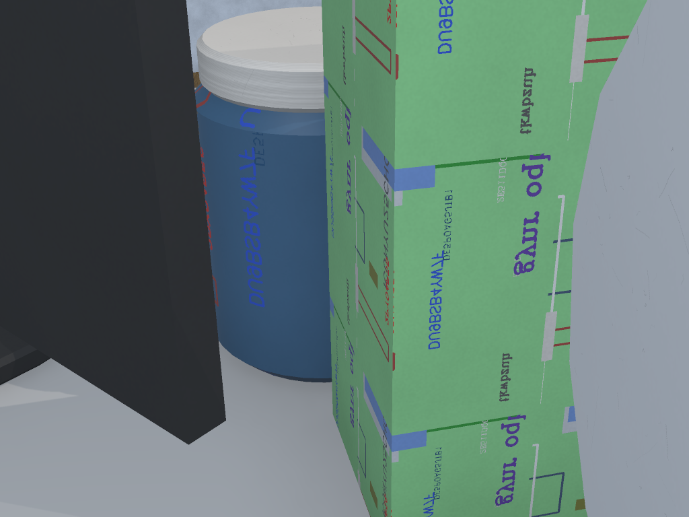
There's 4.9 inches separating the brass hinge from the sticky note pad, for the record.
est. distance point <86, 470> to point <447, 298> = 5.4 inches
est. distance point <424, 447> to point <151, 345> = 4 inches
